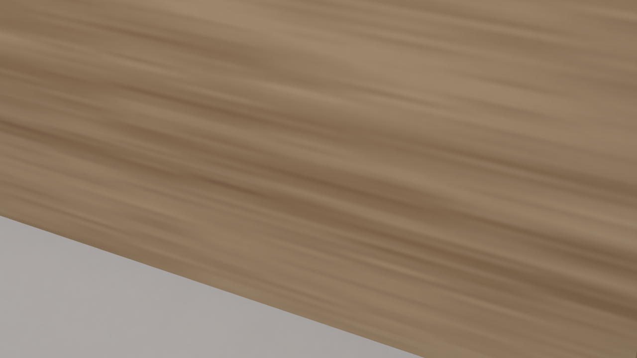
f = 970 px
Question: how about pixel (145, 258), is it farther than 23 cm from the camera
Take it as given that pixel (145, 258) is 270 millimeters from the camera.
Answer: yes

